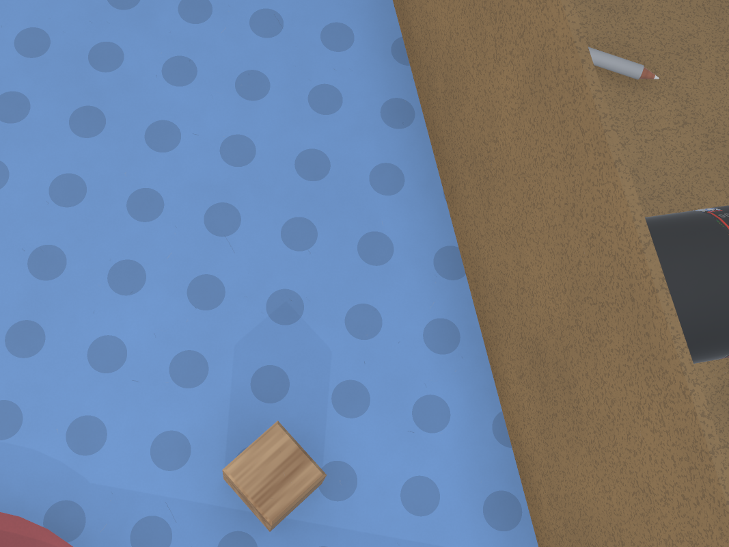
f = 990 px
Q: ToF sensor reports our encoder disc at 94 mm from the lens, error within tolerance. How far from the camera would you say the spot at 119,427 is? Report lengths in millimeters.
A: 532
